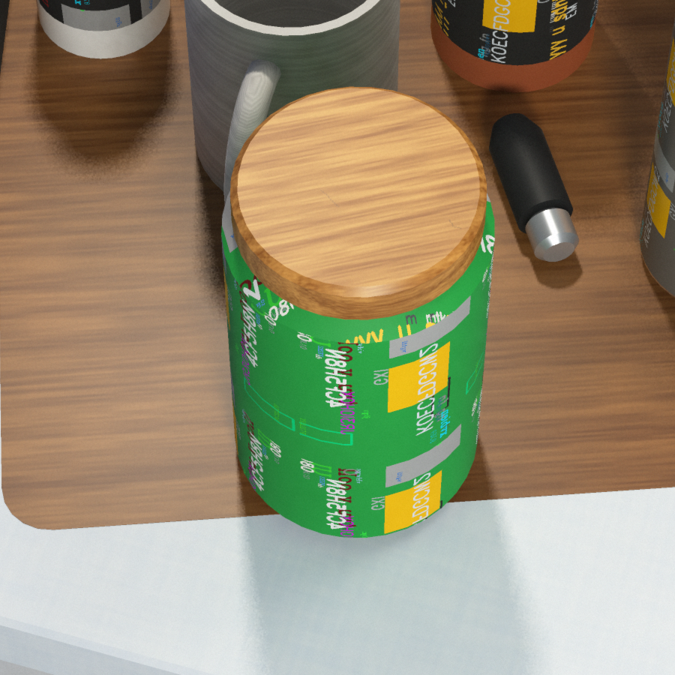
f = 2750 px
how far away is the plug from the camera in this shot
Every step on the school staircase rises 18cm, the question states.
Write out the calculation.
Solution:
True size ≈ 1.8 cm
Endpoints: (507, 198), (560, 177)
Size in pixels = √((560 − 507)² + (198 − 177)²) = 57 px
Distance = focal length × true size / size in pixels = 2750 × 1.8 / 57 = 86.8 cm
